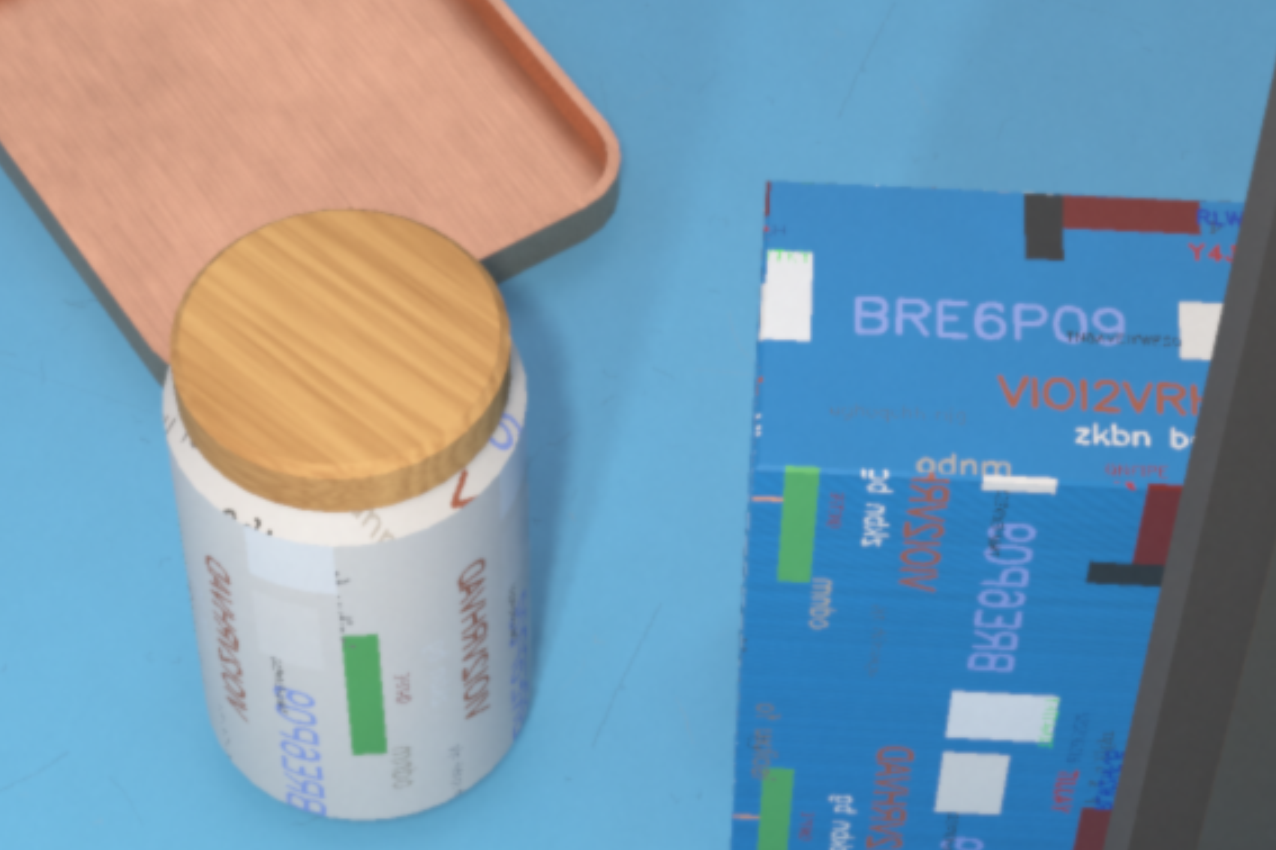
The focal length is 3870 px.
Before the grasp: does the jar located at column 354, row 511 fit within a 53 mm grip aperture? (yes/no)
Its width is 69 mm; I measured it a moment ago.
No.
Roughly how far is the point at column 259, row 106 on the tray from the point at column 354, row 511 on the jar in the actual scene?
Straight line: 232 mm.
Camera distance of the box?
The depth is 710 mm.
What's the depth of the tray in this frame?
The camera is 942 mm from the tray.
